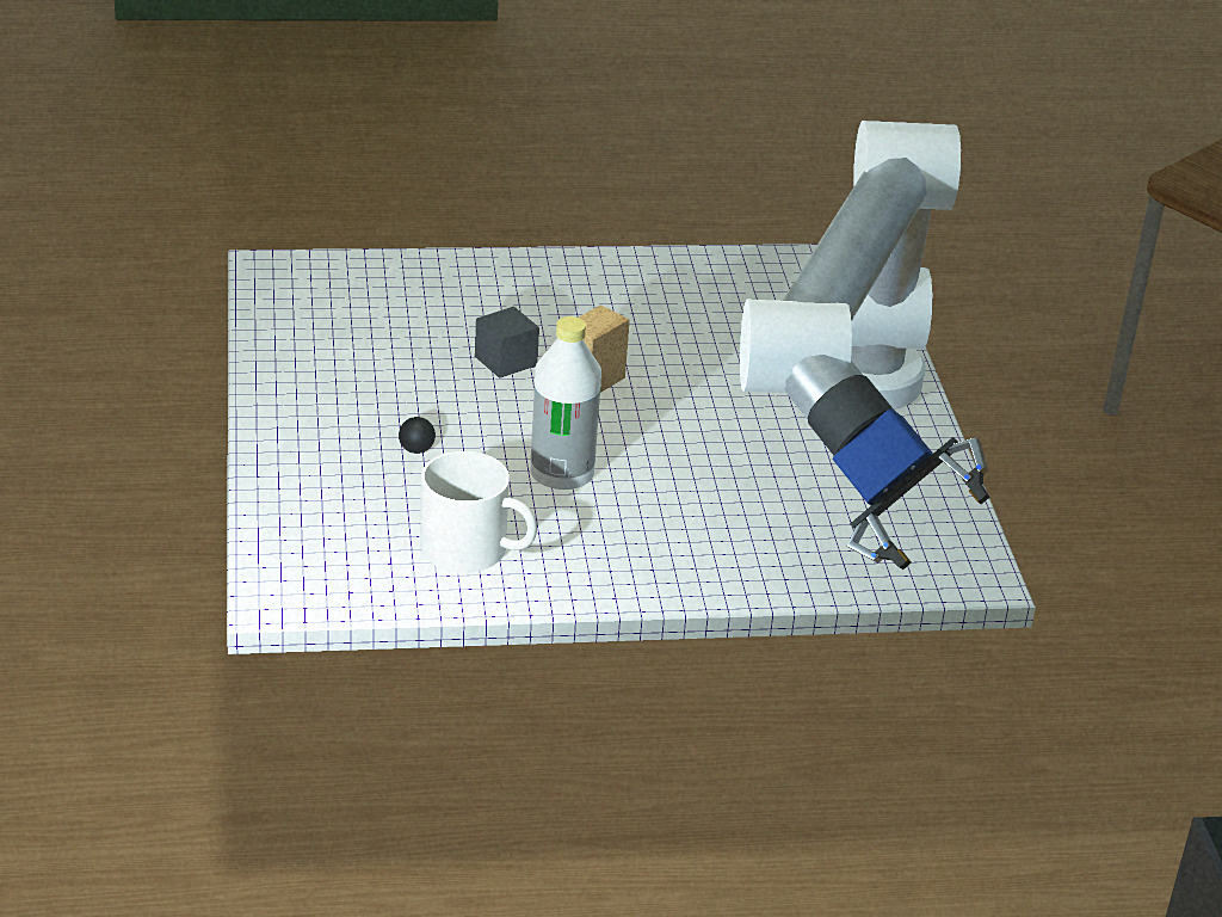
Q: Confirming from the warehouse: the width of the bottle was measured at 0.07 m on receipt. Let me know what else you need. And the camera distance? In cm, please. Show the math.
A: Real span ~ 7.0 cm (your figure)
Edges: (533, 401), (597, 404)
Span in pixels = sqrt((597 - 533)**2 + (404 - 401)**2) = 64 px
Focal length ~ 2420 px
Depth = focal length * real span / span in pixels = 2420 * 7.0 / 64 = 264.7 cm
